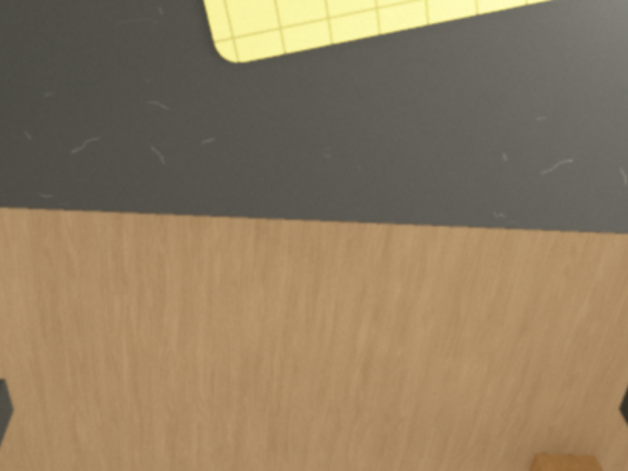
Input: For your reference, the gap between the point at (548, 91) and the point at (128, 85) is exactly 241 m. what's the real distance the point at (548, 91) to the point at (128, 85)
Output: About 241 mm, going by the photo. Is 241 m a typo?
